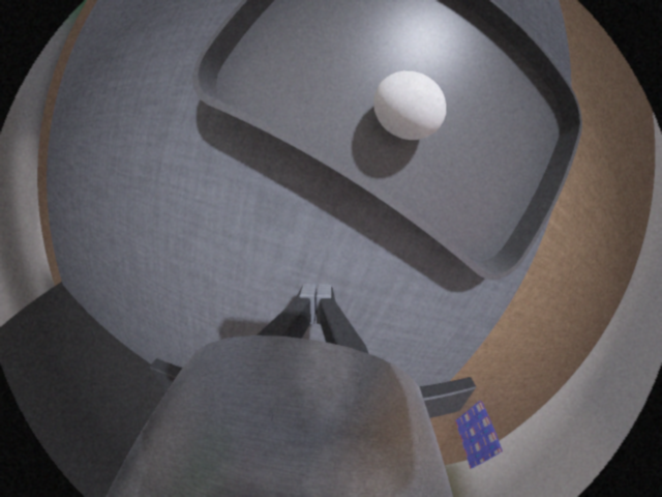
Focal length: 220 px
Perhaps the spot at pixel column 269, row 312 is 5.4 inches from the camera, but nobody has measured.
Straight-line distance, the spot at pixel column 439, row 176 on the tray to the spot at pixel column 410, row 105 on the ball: 2.4 inches.
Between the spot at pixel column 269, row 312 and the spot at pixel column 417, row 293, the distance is 4.8 inches.
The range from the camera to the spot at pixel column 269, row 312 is 6.8 inches.
